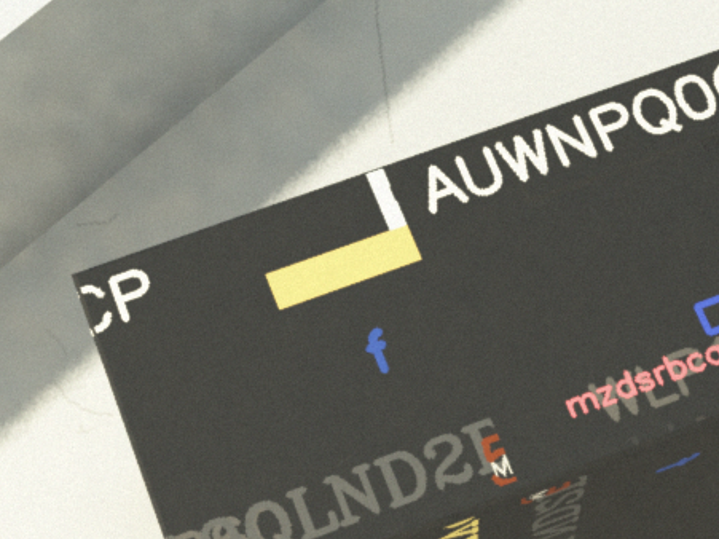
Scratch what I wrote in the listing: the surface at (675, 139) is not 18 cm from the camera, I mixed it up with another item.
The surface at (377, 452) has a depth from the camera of 34 cm.
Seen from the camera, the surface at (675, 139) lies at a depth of 36 cm.
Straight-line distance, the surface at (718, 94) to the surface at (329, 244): 7 cm.
